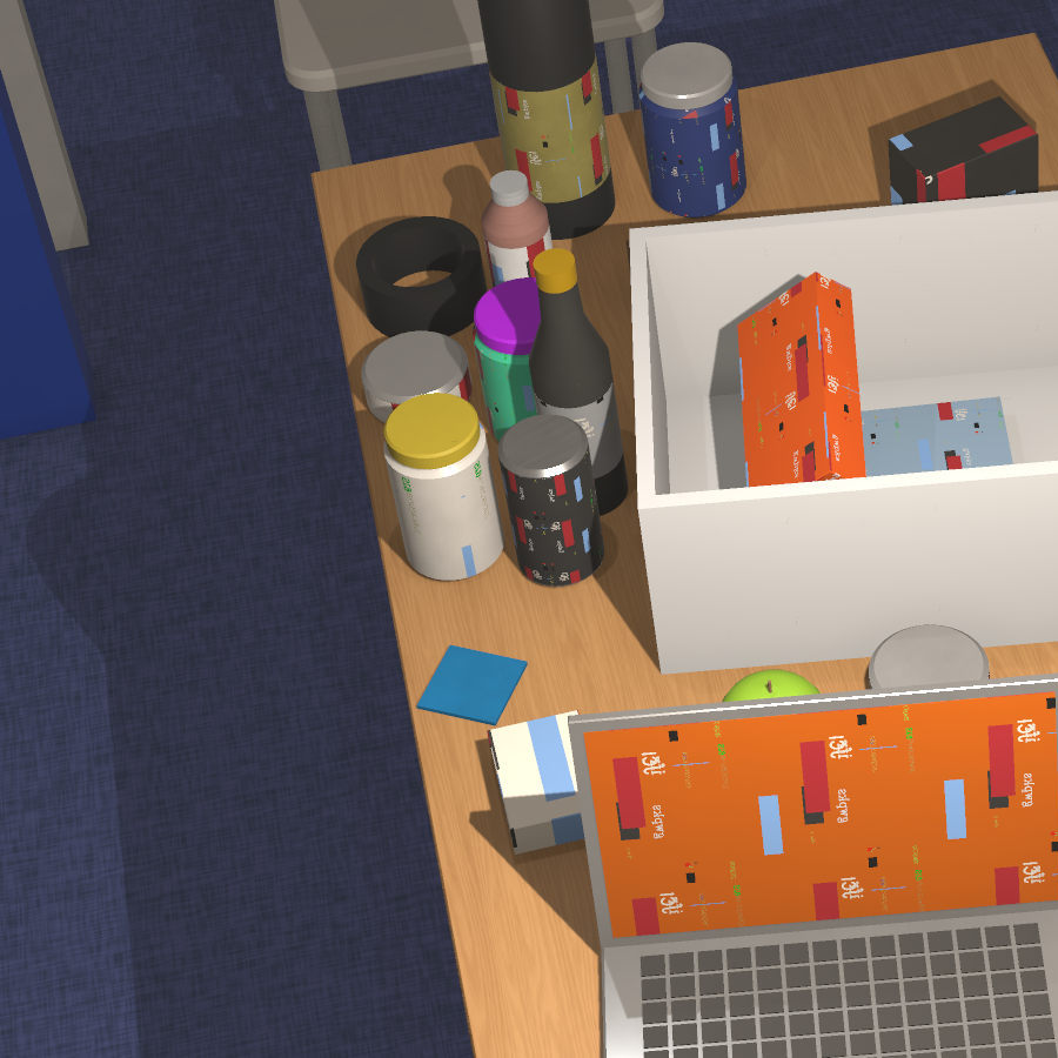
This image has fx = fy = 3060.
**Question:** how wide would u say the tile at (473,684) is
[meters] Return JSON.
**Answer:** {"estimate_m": 0.06}

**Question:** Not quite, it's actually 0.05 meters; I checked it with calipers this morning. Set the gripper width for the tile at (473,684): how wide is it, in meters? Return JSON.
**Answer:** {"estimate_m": 0.05}

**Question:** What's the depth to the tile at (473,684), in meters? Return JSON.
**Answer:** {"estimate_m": 1.8}

